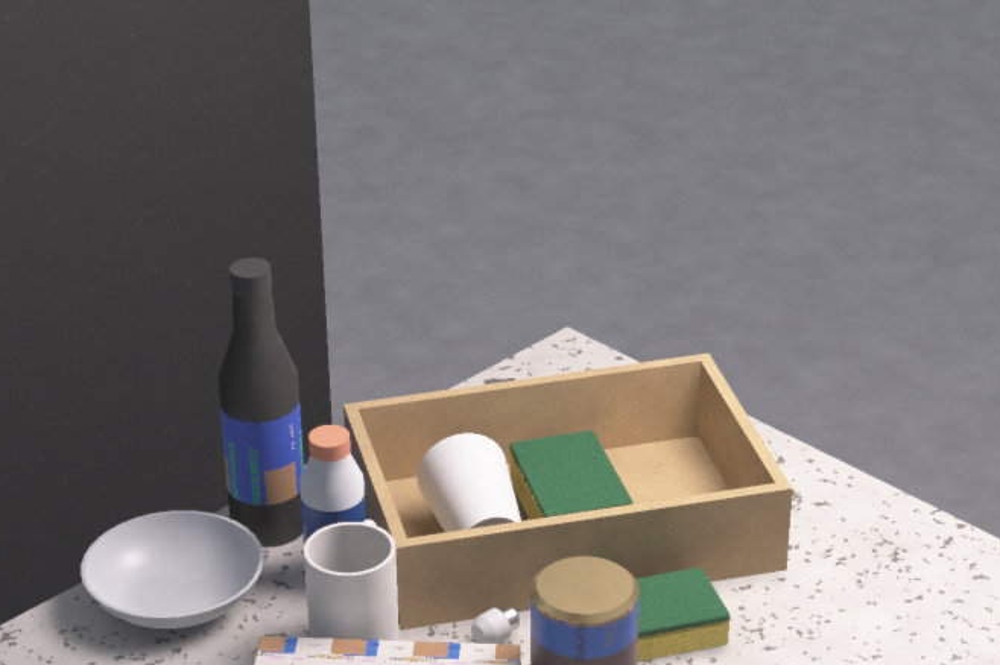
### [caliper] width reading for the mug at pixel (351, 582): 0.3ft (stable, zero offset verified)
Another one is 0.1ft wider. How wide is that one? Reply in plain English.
That would be 0.4ft.

